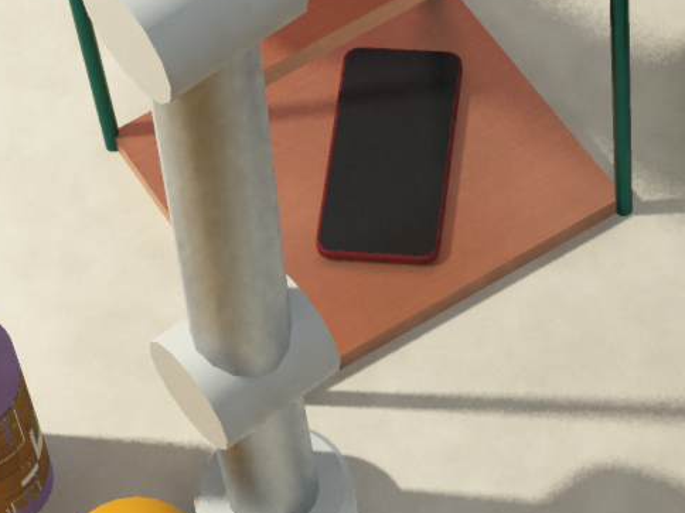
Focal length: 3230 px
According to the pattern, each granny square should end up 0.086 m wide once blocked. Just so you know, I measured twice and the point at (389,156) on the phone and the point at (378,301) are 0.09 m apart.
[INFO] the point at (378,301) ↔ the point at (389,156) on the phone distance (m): 0.09
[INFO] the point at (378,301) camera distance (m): 1.74
